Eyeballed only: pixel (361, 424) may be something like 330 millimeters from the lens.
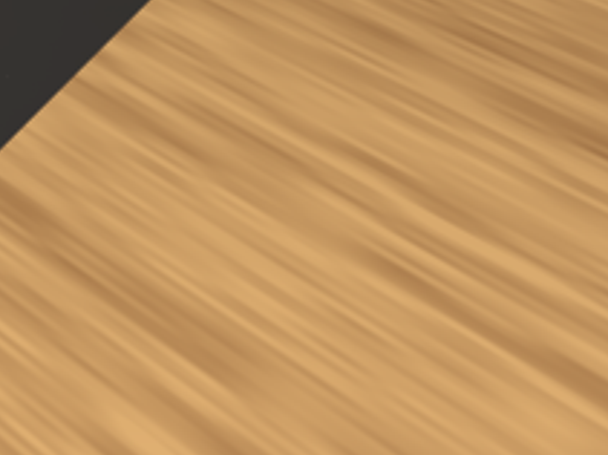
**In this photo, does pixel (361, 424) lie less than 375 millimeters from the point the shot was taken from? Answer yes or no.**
Yes.

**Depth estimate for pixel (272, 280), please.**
It's about 324 millimeters away.

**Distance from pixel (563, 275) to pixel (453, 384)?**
Just about 44 millimeters.

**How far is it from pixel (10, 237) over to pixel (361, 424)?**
It's about 144 millimeters.

